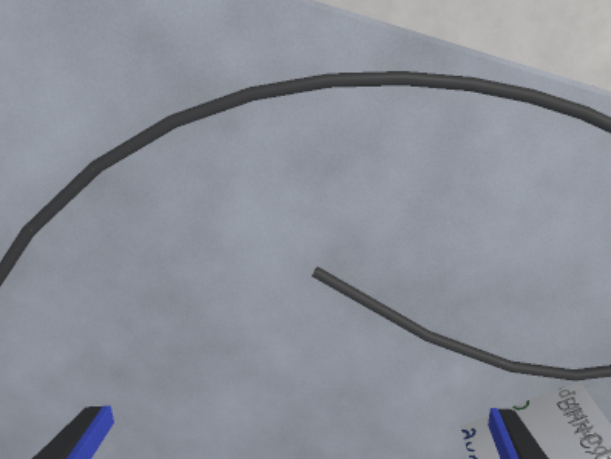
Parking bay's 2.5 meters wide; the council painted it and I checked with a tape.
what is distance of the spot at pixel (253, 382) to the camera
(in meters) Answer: 0.236 meters
